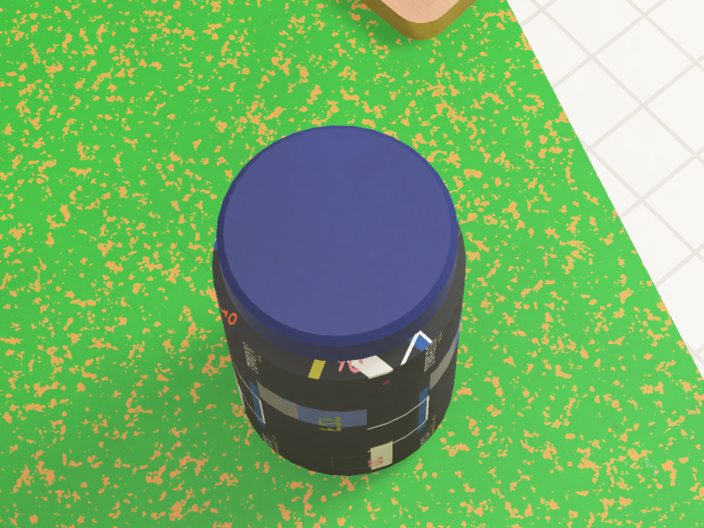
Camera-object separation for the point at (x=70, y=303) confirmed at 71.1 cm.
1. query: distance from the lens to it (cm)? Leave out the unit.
71.1
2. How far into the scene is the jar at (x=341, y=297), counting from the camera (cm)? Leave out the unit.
55.8
